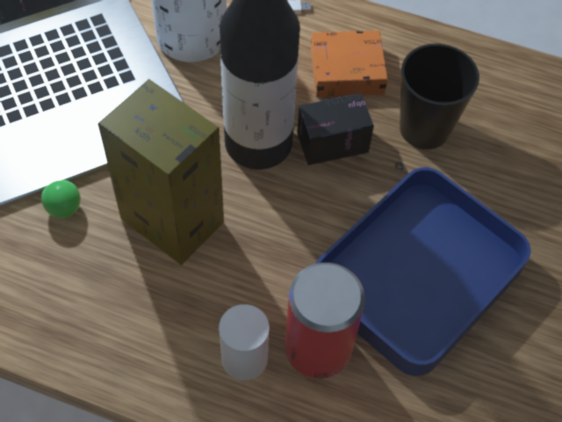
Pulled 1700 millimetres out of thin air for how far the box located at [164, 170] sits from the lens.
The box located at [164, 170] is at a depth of 779 millimetres.
